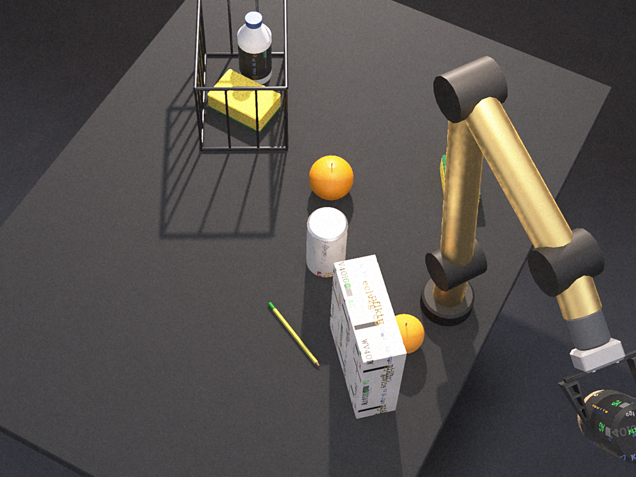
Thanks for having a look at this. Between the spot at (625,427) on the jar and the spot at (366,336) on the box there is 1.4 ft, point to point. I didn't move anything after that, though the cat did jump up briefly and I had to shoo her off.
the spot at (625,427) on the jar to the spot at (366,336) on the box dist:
1.4 ft
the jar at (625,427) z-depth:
5.1 ft
